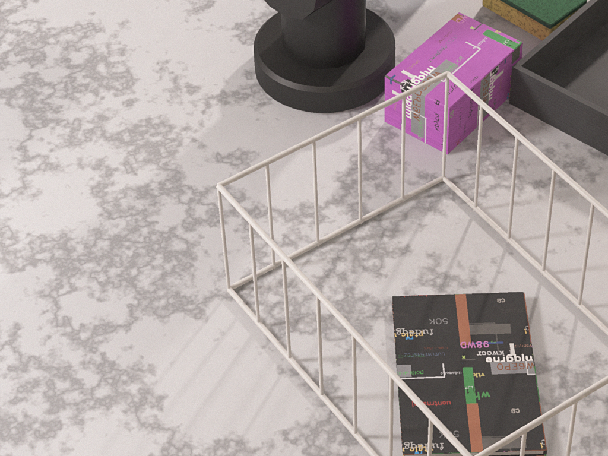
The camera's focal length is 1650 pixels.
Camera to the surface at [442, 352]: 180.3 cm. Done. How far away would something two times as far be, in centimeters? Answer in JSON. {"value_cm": 360.6}
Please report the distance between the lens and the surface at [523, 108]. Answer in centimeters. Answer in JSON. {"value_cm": 208}
